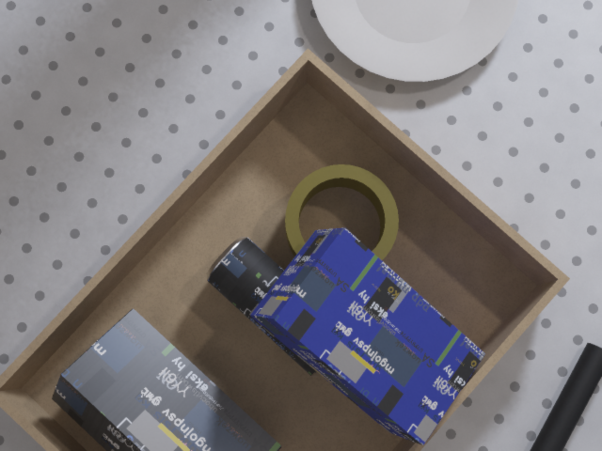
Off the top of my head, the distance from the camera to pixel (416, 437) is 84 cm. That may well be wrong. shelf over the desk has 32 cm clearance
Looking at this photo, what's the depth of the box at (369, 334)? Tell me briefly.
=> The range from the camera to the box at (369, 334) is 77 cm.
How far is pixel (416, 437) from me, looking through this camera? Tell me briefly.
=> The z-distance from the camera to pixel (416, 437) is 78 cm.
